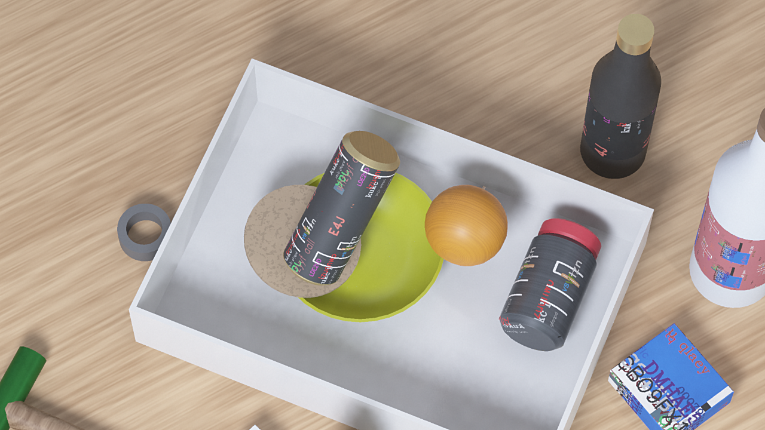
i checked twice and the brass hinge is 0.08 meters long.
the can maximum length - 0.14 meters
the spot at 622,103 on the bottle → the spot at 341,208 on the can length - 0.26 meters
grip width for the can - 0.05 meters
